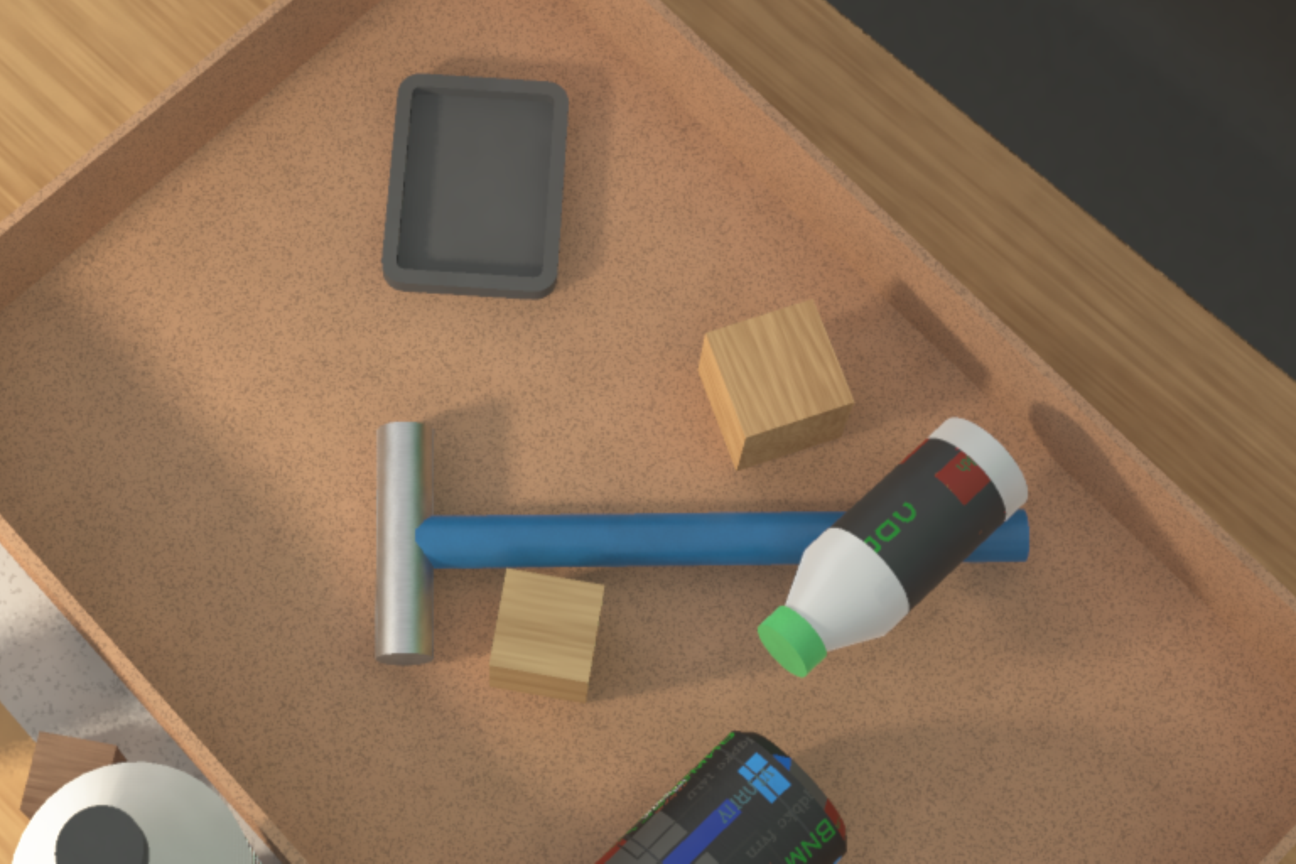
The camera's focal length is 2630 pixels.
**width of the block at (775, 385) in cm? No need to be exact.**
6

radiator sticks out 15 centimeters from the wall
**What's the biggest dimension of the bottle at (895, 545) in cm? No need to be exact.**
14

